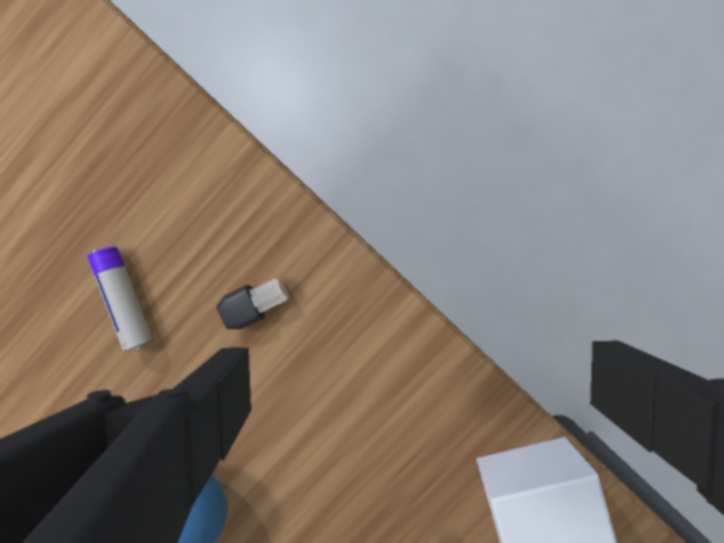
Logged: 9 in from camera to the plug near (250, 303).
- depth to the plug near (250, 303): 9 in.
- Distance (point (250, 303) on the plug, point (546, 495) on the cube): 6 in.
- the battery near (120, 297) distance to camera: 9 in.
